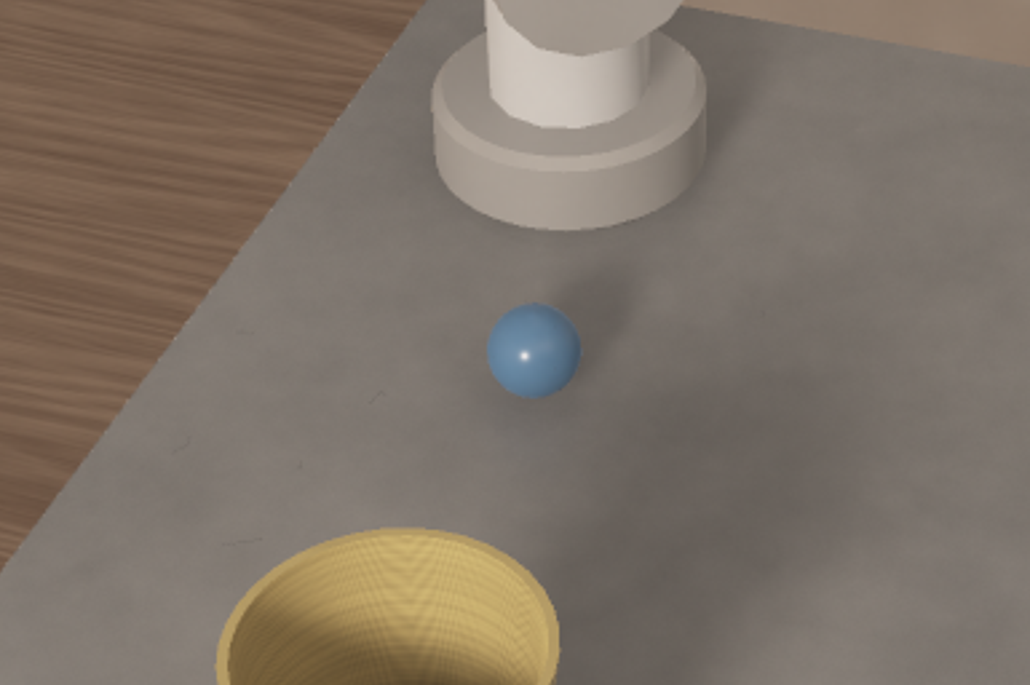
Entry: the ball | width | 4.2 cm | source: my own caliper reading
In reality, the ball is 4.2 cm wide.
